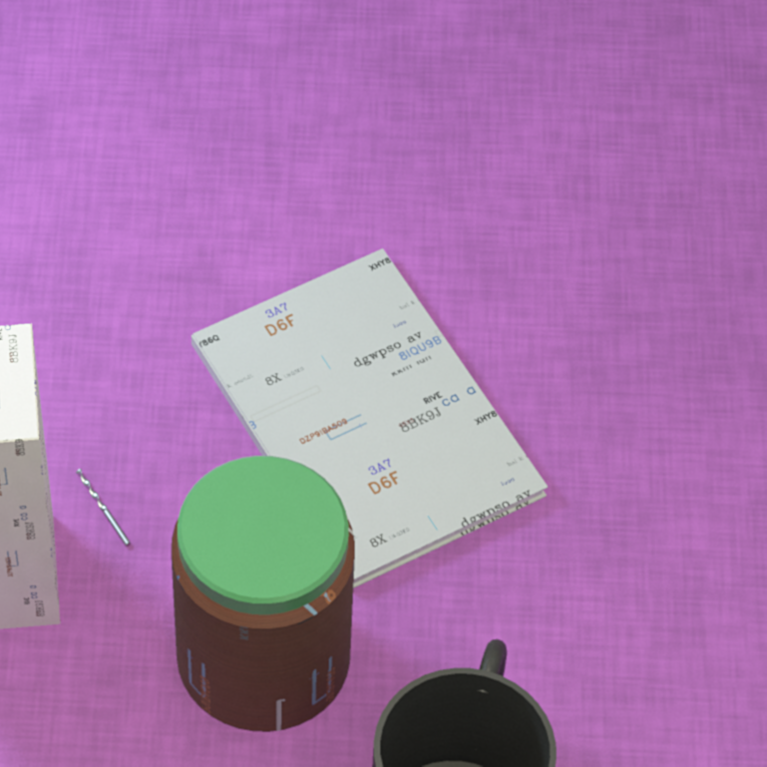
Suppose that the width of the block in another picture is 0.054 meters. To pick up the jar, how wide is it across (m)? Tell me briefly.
That'd be about 0.09 meters.
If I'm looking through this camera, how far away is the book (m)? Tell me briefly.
1.7 meters from the camera.
